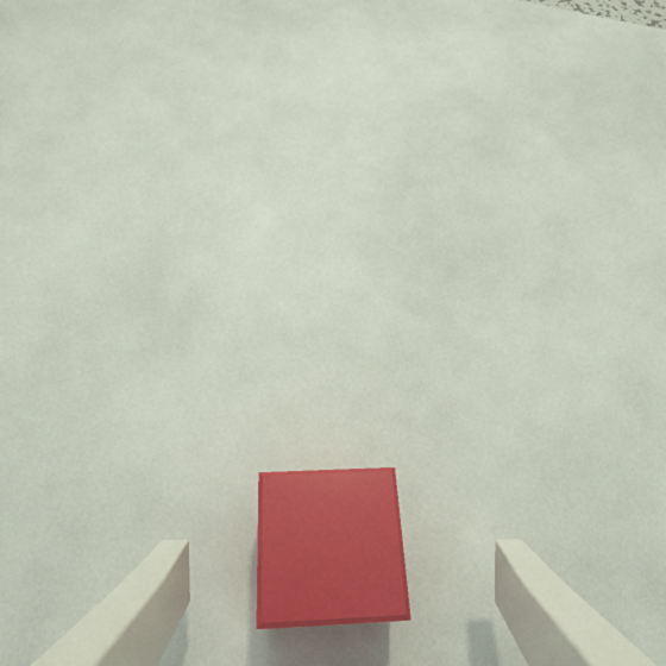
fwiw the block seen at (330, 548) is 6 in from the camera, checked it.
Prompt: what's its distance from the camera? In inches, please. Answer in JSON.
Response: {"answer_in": 6}

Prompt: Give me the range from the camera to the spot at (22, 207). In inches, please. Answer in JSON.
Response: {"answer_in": 10.1}

